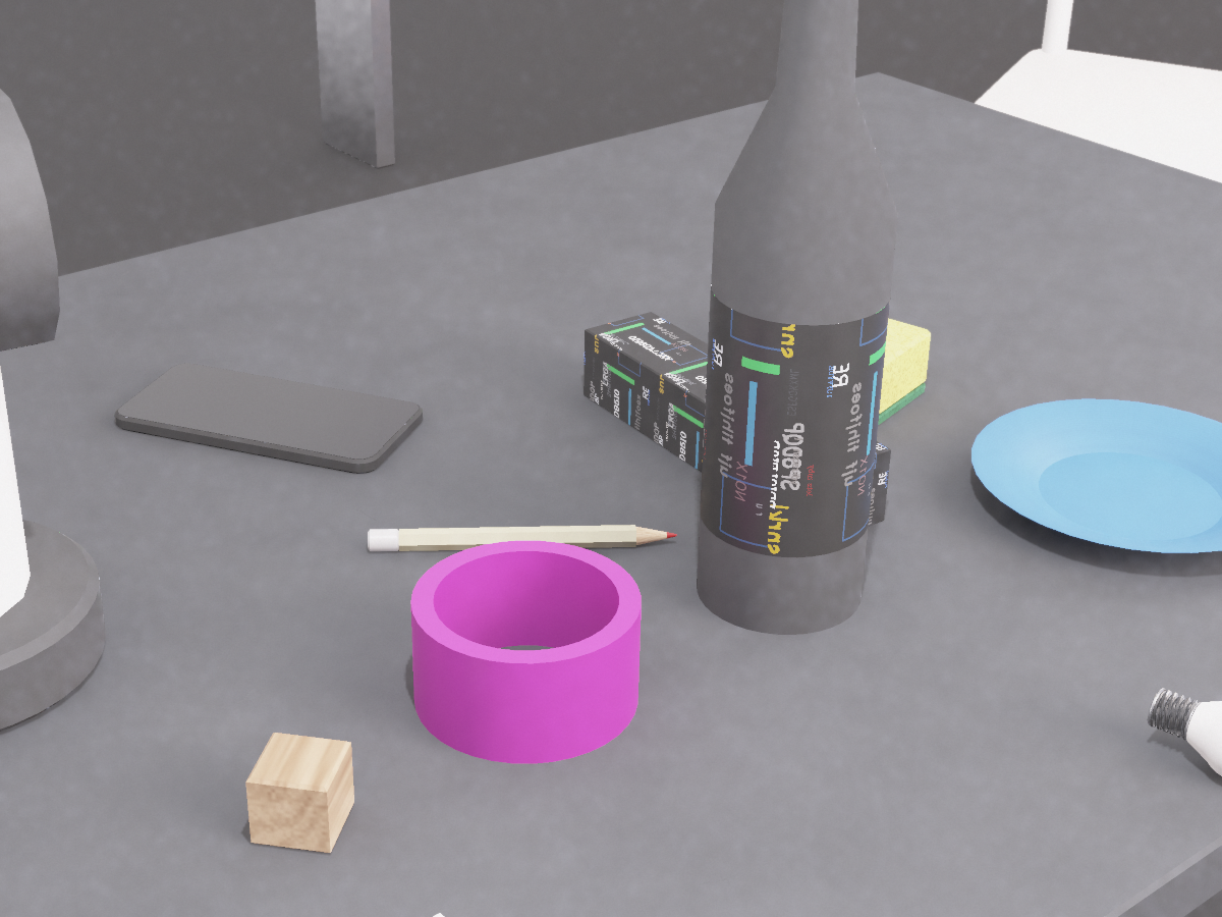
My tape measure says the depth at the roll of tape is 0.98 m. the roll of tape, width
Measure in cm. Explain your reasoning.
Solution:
Depth = 98.0 cm (given)
Opposite edges: (412, 652), (639, 652)
Size in the image = 639 − 412 = 227 px
Focal length ≈ 1910 px
Actual size = depth × size in the image / focal length = 98.0 × 227 / 1910 = 11.6 cm
